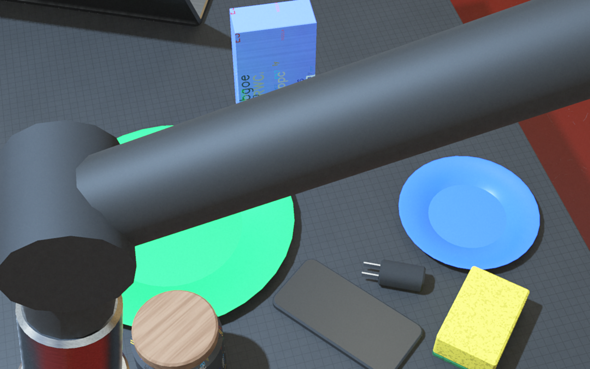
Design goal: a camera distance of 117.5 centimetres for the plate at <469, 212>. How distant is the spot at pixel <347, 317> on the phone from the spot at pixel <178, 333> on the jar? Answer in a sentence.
The straight-line distance between the spot at pixel <178, 333> on the jar and the spot at pixel <347, 317> on the phone is 19.4 centimetres.
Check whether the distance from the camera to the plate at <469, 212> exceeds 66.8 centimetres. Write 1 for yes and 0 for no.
1
